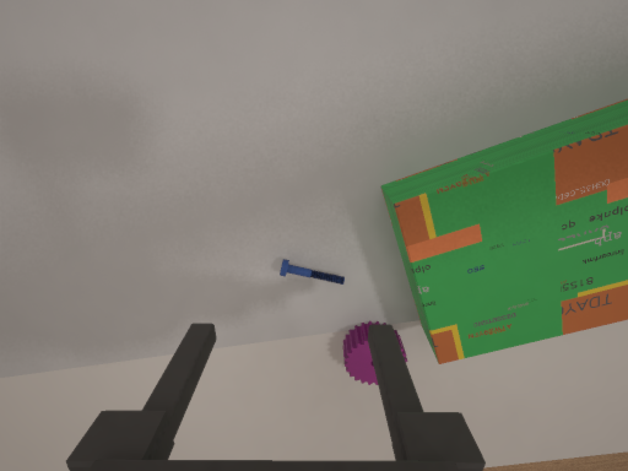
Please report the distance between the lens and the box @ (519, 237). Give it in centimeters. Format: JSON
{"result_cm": 14.9}
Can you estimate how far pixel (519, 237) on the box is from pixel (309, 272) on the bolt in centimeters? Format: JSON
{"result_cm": 12}
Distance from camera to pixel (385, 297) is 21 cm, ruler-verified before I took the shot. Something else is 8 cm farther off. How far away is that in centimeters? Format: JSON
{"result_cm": 29}
